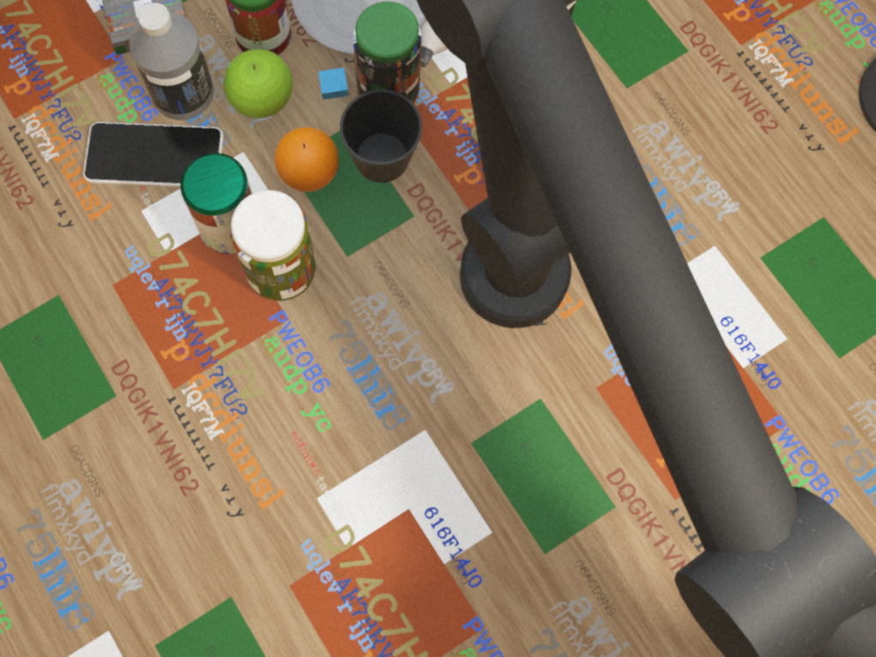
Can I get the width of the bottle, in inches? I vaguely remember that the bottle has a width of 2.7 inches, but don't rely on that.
Roughly 2.6 inches.
